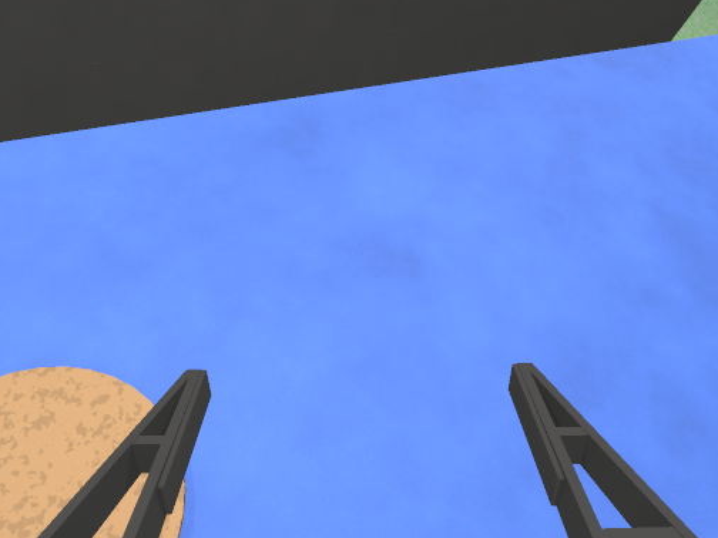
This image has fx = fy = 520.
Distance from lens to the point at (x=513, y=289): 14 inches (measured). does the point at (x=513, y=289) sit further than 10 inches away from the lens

yes

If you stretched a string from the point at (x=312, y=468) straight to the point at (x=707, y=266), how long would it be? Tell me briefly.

Straight line: 13.1 inches.

